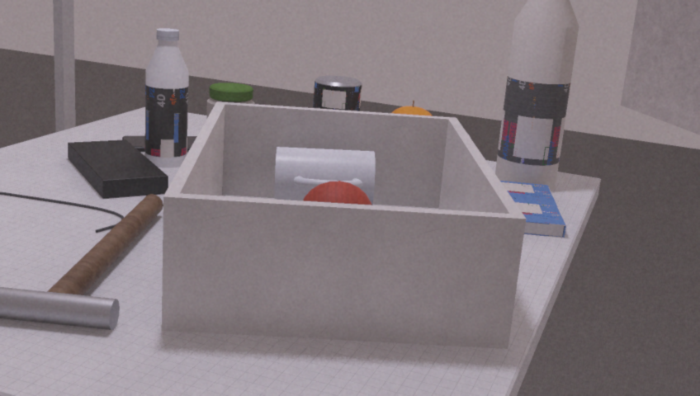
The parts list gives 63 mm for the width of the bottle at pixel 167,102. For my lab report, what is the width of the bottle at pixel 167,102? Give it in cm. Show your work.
Physical size ≈ 6.3 cm (given)
Answer: 6.3 cm
